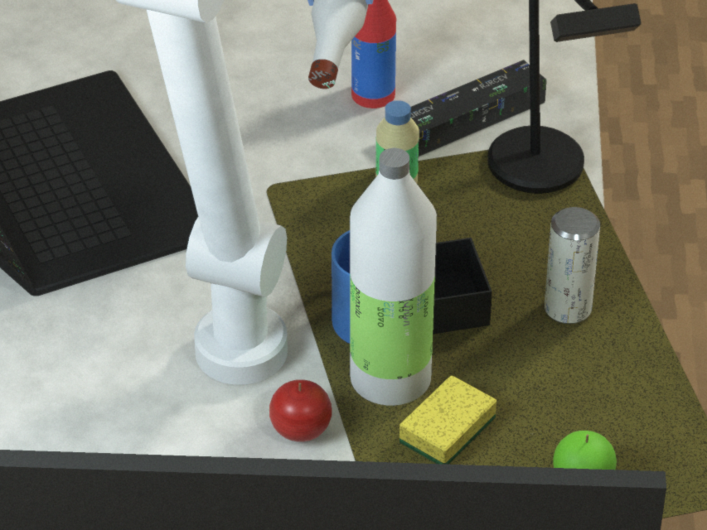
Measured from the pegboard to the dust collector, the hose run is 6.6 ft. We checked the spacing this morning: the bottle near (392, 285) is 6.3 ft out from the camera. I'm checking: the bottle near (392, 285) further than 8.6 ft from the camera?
No
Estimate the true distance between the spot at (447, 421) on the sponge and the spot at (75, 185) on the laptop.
1.6 ft
